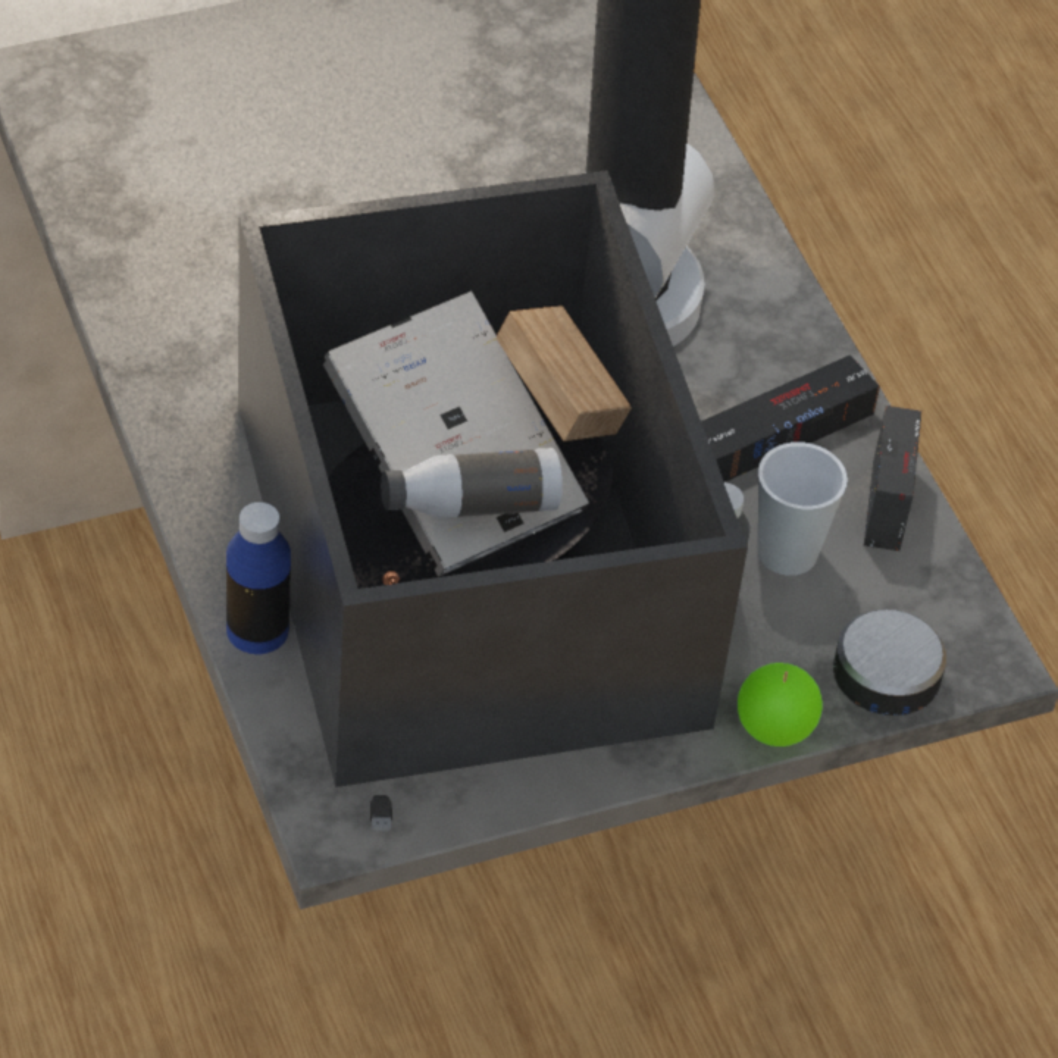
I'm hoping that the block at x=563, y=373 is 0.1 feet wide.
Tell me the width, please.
The block at x=563, y=373: about 0.2 feet.
